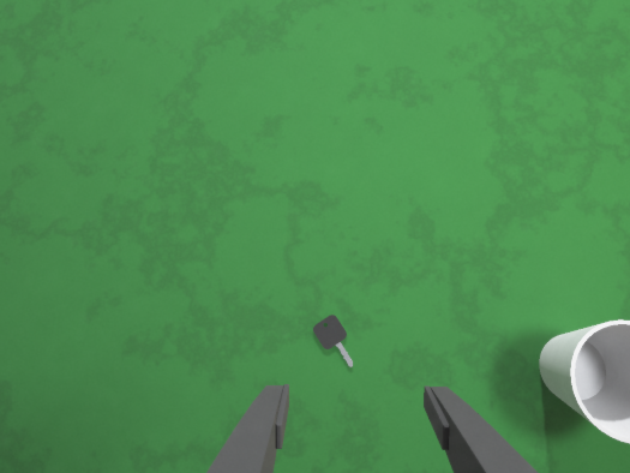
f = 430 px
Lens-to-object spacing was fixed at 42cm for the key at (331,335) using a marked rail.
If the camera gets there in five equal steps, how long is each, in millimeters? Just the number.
84
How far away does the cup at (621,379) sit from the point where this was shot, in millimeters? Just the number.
378
